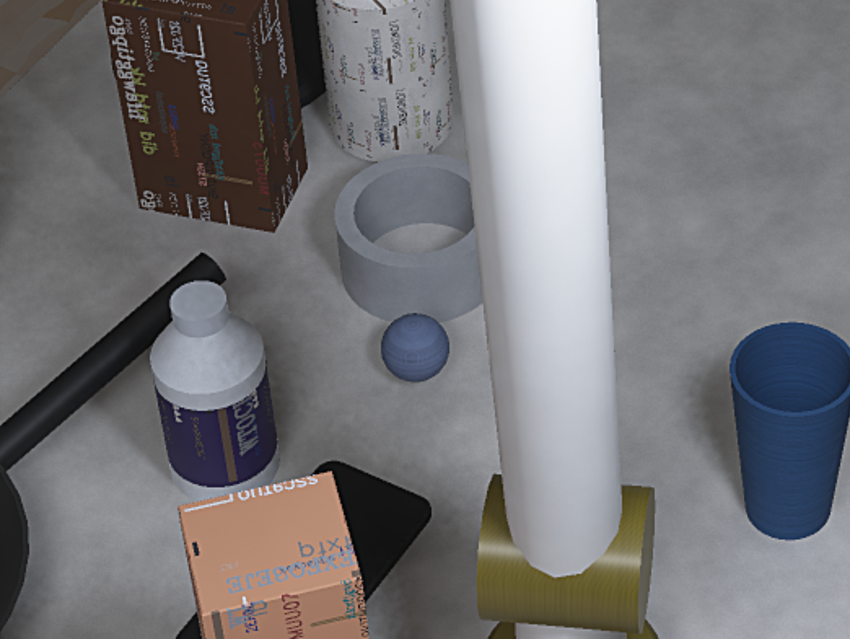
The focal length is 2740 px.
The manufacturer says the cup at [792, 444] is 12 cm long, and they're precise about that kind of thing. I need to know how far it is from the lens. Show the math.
Actual span = 12.0 cm, as given
Opposite edges: (793, 323), (793, 538)
Span in pixels = 538 - 323 = 215 px
Distance = focal length * actual span / span in pixels = 2740 * 12.0 / 215 = 152.9 cm
